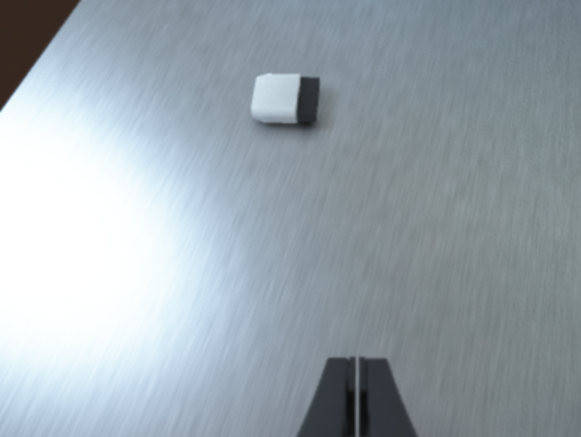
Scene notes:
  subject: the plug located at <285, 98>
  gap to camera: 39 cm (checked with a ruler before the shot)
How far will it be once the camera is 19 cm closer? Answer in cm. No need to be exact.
20
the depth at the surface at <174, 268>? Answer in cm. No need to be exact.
34
